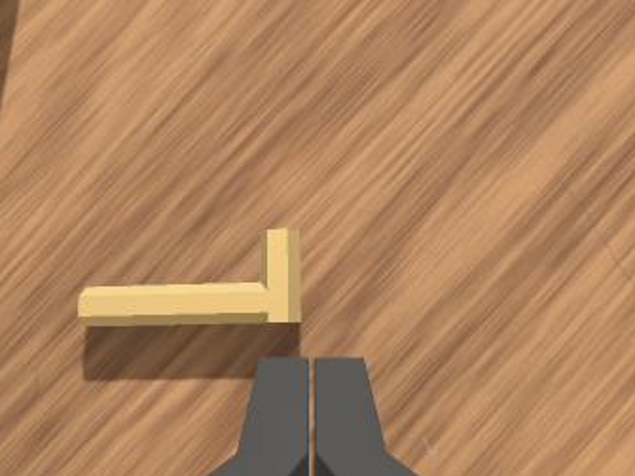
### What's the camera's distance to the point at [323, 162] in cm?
14.9 centimetres

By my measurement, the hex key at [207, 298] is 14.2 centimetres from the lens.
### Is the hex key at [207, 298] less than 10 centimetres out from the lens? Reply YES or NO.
NO

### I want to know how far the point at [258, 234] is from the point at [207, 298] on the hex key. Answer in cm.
1.7 centimetres

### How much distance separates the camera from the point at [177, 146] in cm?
15.4 centimetres

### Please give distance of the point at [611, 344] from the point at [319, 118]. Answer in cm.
7.3 centimetres

